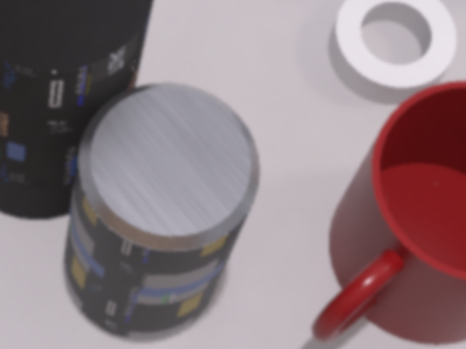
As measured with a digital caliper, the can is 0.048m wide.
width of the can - 0.048m
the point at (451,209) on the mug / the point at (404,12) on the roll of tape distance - 0.074m
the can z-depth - 0.457m
